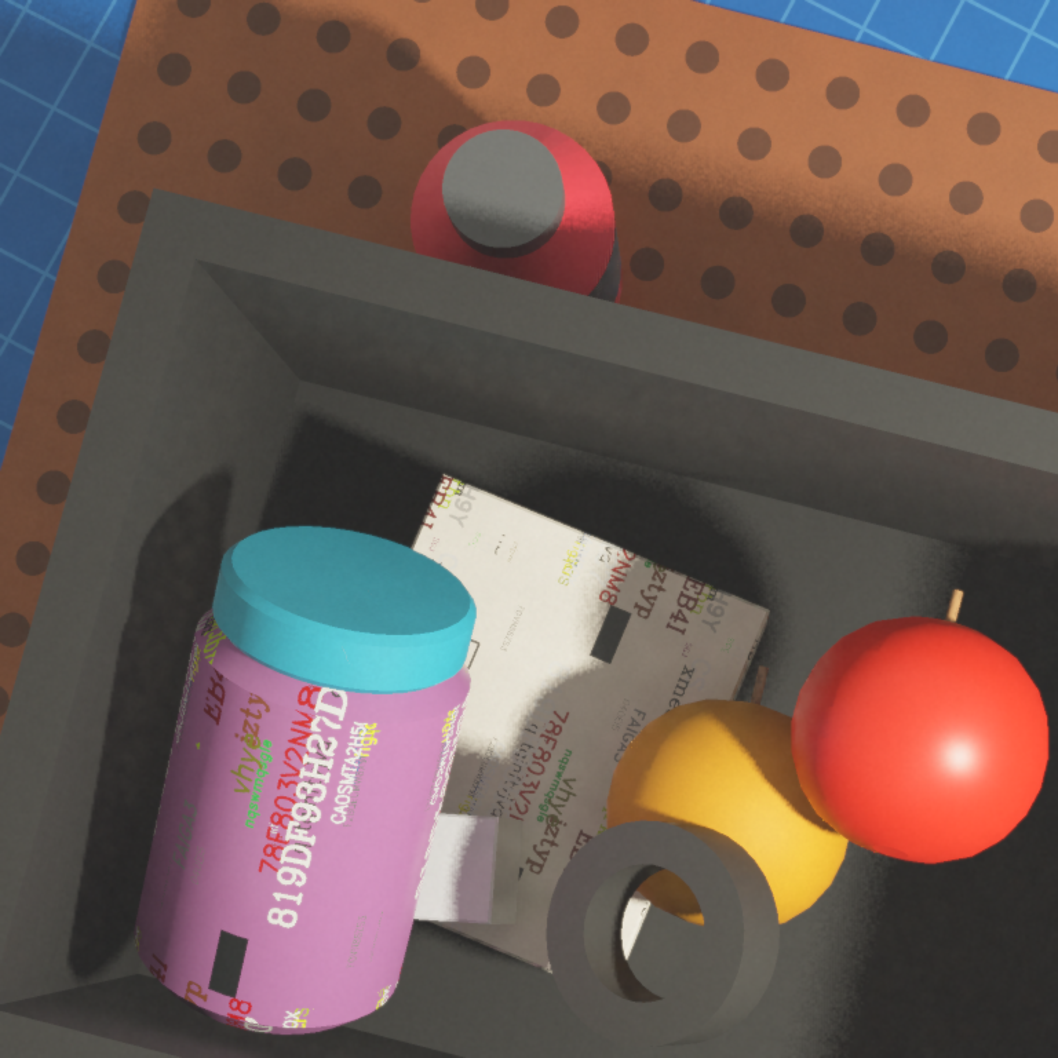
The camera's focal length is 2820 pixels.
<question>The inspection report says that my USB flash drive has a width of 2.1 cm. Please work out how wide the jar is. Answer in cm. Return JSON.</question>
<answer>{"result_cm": 6.4}</answer>
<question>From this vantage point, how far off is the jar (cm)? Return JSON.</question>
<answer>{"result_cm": 63.2}</answer>
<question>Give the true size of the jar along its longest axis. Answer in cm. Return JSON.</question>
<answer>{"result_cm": 11.9}</answer>
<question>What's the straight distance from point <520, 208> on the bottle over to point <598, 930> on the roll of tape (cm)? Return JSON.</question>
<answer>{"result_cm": 17.8}</answer>
